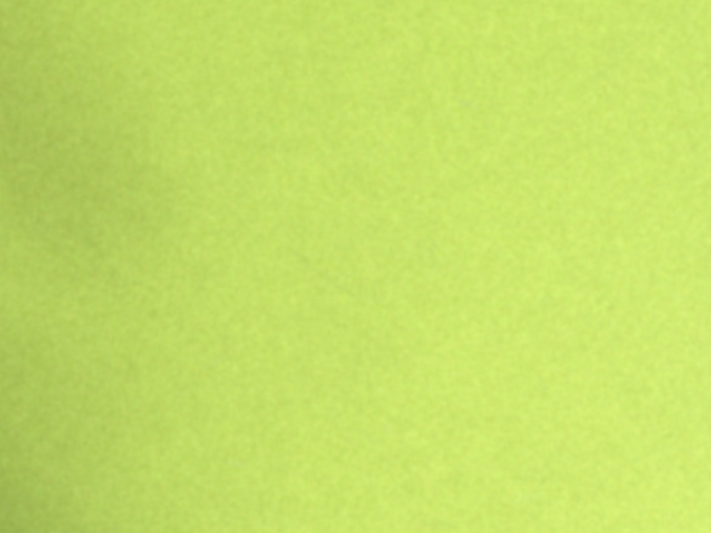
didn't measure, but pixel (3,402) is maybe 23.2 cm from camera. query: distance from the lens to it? Approximately 19.7 cm.
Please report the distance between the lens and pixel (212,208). Maybe 18.9 cm.
